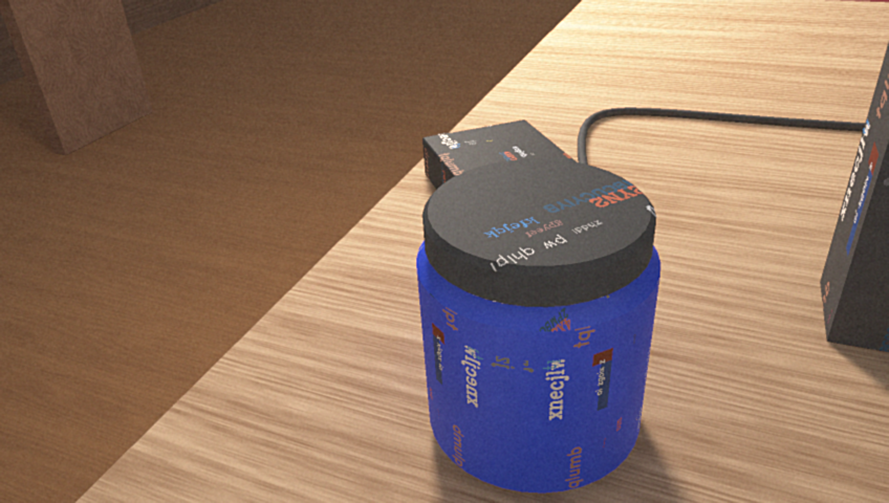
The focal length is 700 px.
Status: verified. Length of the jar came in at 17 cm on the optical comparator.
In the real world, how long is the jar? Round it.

17 cm

